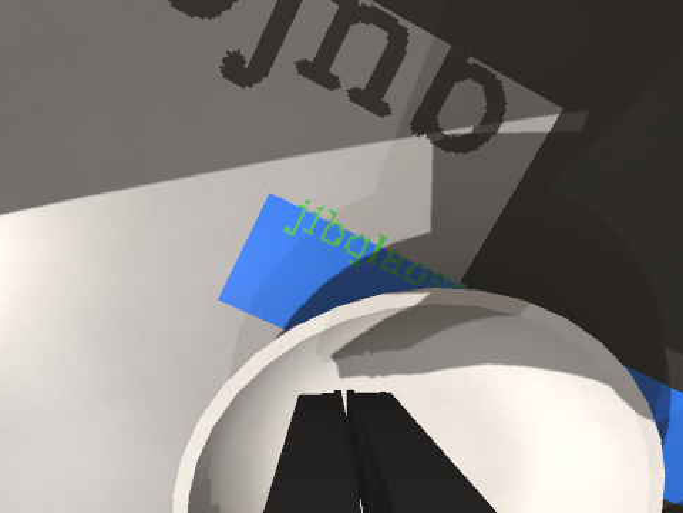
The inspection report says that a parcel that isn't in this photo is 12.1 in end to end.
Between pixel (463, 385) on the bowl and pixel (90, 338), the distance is 3.3 in.
